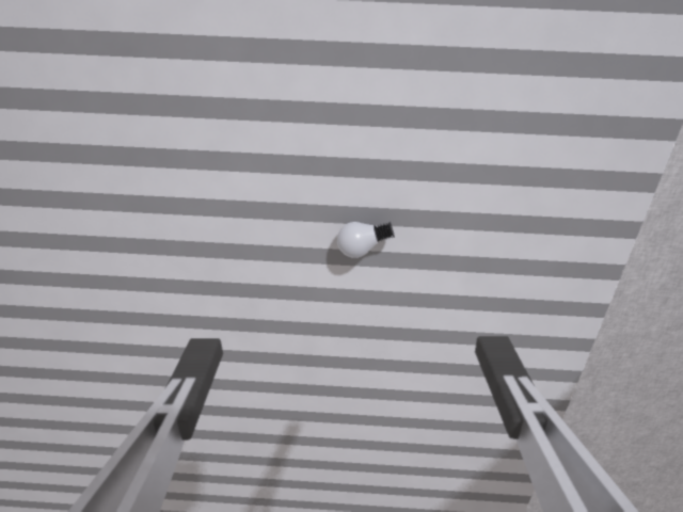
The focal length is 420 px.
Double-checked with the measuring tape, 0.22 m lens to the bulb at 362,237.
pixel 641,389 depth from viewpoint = 1.25 m
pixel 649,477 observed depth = 1.43 m
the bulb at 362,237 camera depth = 0.22 m
